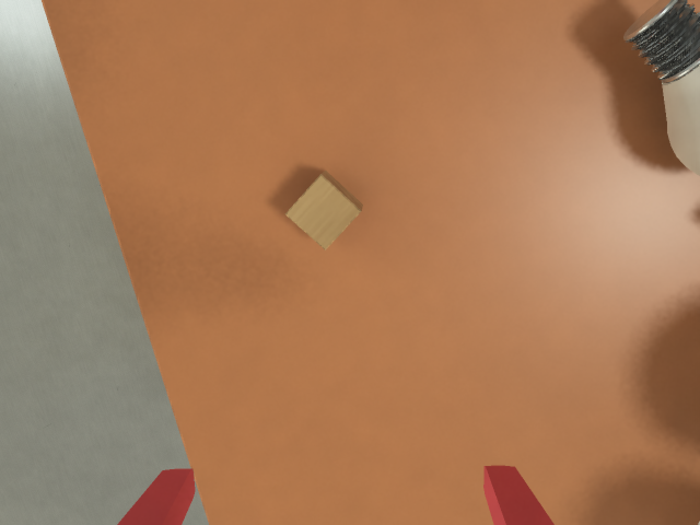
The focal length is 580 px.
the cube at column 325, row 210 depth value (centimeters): 26
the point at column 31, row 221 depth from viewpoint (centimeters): 115
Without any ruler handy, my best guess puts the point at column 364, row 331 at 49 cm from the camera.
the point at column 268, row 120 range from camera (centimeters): 27
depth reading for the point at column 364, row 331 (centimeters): 30
